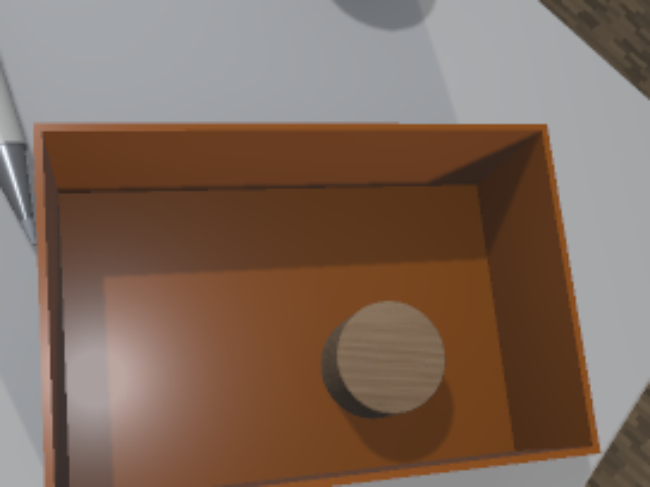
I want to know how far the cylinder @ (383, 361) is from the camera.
approx. 9.2 in
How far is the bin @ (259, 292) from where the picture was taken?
approx. 10 in
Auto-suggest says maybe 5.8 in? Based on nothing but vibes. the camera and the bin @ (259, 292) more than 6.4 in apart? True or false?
true
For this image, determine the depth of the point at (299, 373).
approx. 9.8 in
